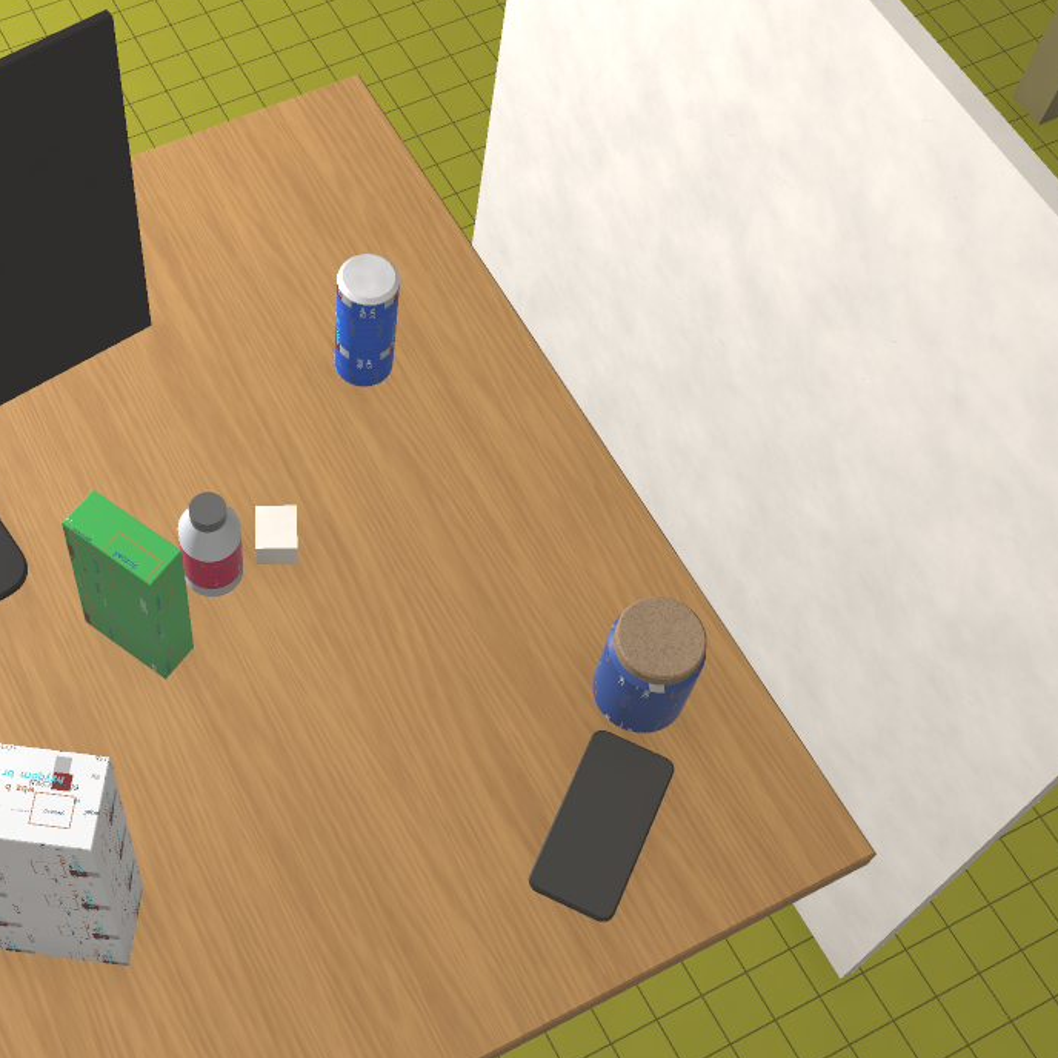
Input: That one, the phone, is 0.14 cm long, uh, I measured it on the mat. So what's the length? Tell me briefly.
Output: 0.14 cm can't be right. It looks like about 0.14 m.
